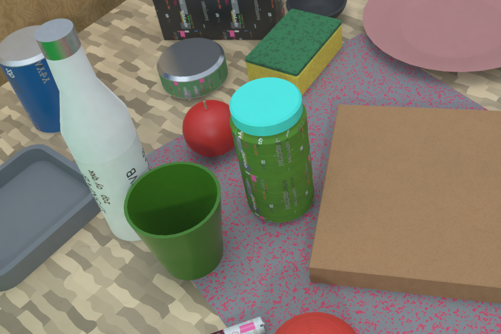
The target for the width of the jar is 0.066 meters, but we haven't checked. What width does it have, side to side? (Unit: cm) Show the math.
Depth ≈ 53.8 cm
Opposite edges: (236, 153), (309, 146)
Size in the image = √((309 - 236)² + (153 - 146)²) = 73 px
Focal length ≈ 610 px
Actual size = depth · size in the image / focal length = 53.8 · 73 / 610 = 6.4 cm
